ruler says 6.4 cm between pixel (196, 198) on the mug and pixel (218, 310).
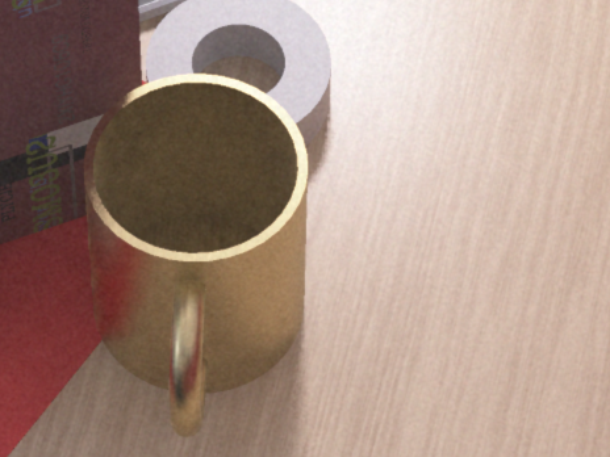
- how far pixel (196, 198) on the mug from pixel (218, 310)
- 6.4 cm.
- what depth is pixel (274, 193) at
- 97.3 cm.
